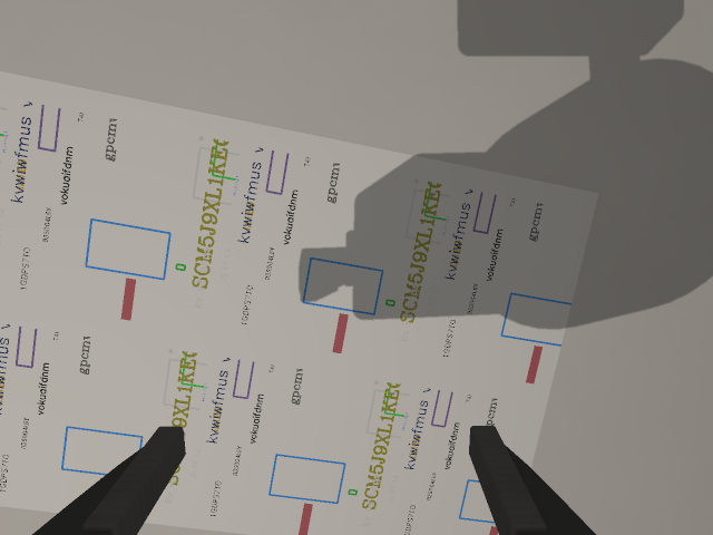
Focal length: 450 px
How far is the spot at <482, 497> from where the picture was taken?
246 millimetres
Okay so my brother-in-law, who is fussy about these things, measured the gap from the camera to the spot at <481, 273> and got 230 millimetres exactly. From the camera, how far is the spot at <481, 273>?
230 millimetres
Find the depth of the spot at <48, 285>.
215 millimetres
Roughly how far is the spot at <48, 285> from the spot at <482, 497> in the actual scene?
249 millimetres
